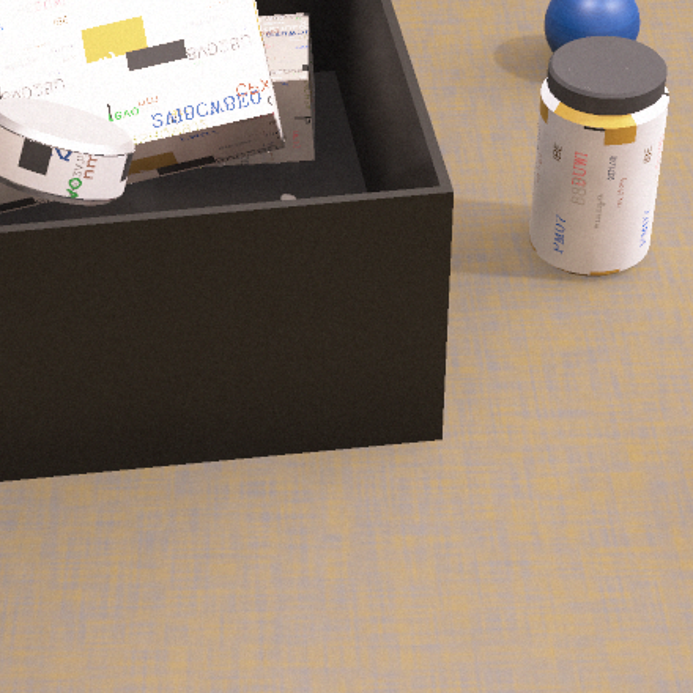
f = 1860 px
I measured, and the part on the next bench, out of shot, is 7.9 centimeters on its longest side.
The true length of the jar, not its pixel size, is 14.3 centimeters.
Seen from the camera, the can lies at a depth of 100.1 centimeters.
